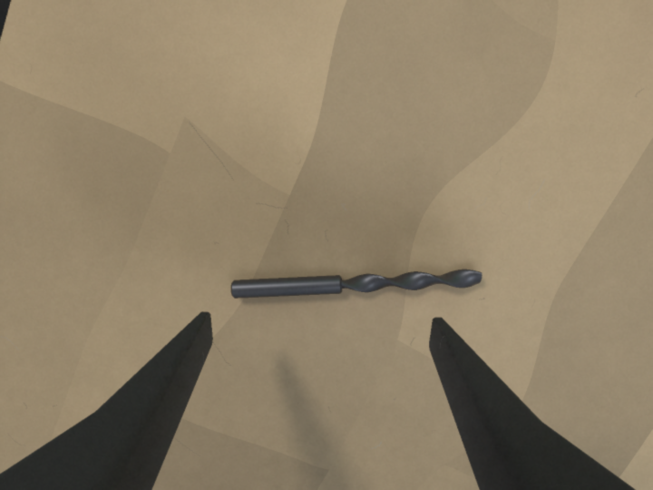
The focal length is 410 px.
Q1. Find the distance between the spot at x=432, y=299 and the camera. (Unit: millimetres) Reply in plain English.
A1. Its depth is about 143 millimeters.

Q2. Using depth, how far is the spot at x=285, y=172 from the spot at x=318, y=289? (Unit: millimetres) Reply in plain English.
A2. That's roughly 41 millimeters.

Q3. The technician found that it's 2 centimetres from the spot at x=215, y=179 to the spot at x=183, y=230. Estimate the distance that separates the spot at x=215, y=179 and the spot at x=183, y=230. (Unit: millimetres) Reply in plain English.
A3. You said it's 20 millimeters.

